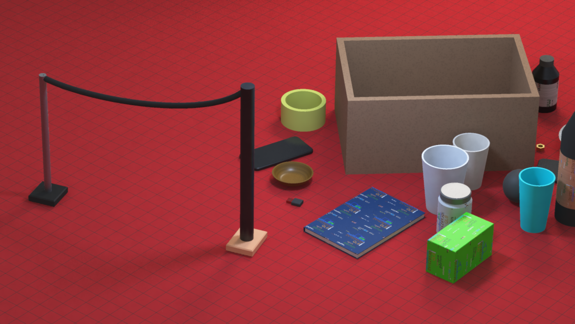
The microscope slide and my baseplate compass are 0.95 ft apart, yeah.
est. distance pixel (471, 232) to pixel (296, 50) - 2.9 ft
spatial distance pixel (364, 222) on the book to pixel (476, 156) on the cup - 0.9 ft
